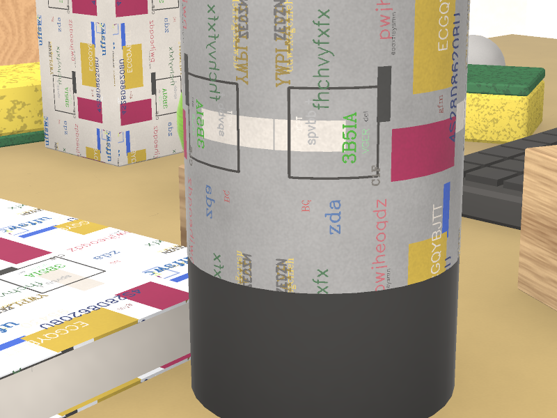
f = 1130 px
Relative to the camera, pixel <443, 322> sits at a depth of 12 inches.
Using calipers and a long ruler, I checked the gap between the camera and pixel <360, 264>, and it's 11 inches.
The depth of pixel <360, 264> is 11 inches.
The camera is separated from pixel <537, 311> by 15 inches.
